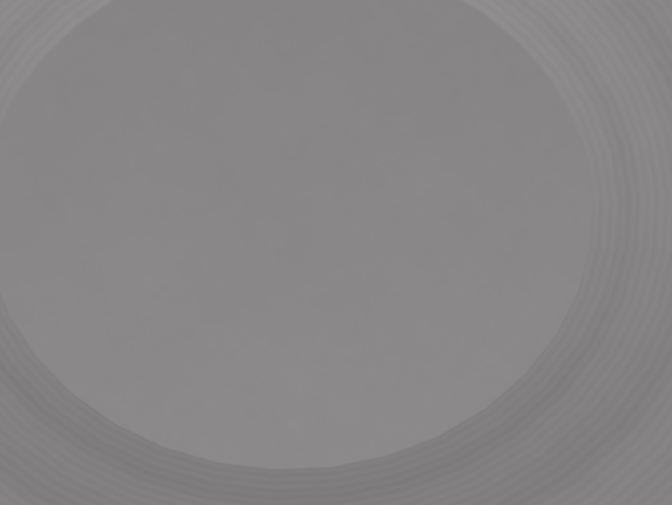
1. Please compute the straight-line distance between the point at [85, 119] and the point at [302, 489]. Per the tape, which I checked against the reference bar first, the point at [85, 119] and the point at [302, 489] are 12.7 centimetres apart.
12.7 centimetres
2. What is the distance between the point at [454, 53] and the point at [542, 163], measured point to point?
4.3 centimetres
